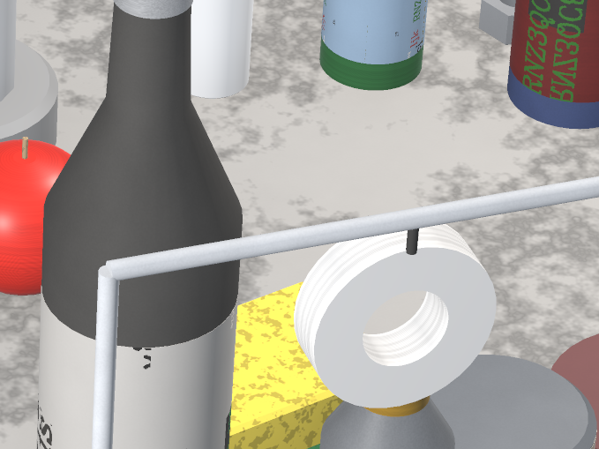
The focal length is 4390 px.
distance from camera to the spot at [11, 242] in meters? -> about 1.89 meters
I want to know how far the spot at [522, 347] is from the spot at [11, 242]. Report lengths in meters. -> about 0.23 meters
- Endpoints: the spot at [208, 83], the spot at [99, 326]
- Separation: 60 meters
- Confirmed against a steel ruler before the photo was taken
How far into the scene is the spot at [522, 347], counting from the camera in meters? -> about 1.93 meters
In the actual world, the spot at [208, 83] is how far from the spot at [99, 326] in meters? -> 60 meters can't be right. It looks like about 0.61 meters.
